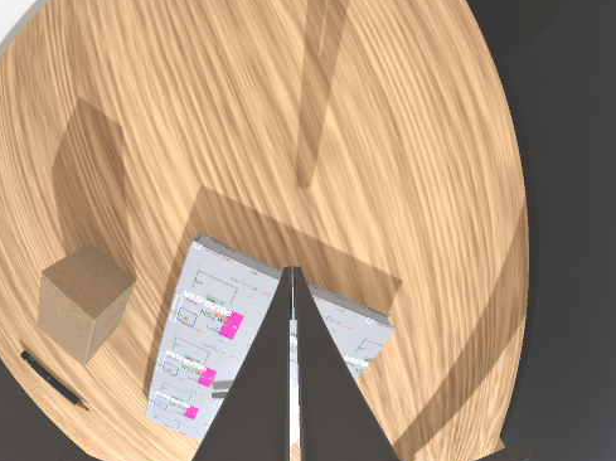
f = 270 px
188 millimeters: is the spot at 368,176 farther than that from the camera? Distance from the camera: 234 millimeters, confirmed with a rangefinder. yes
